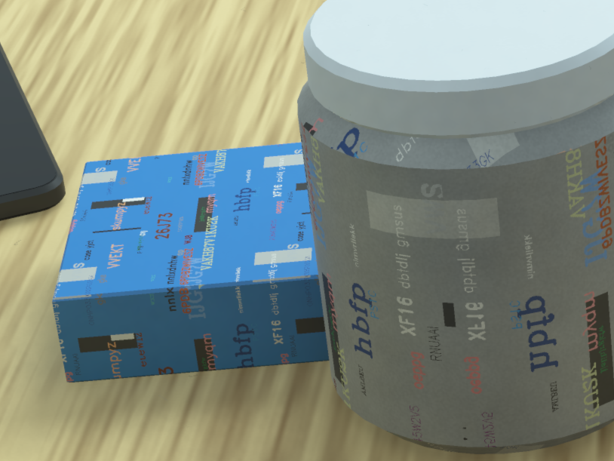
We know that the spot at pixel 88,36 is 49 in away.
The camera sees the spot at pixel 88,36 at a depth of 49 in.
